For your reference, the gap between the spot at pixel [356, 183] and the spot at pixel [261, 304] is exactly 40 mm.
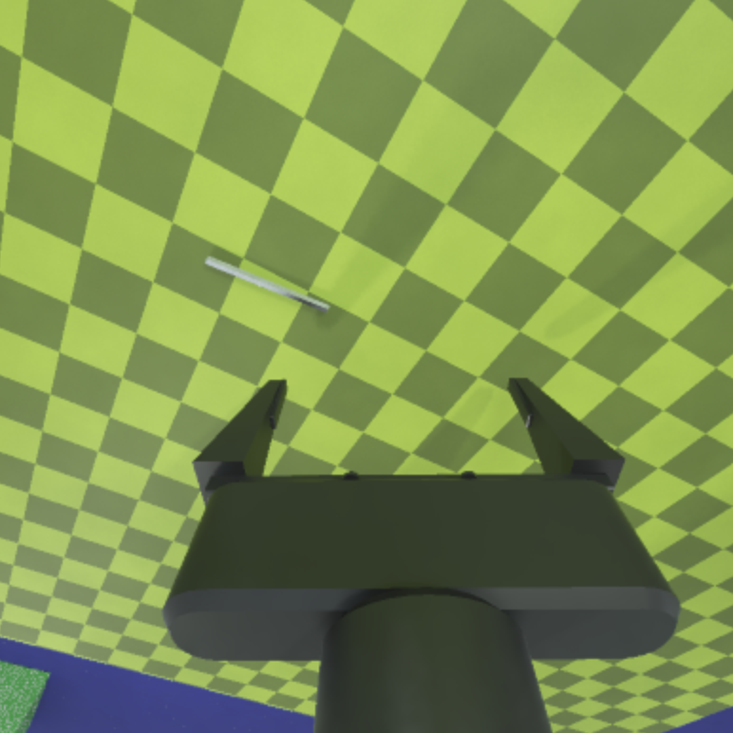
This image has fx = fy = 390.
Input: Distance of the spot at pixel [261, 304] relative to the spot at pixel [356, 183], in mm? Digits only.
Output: 40
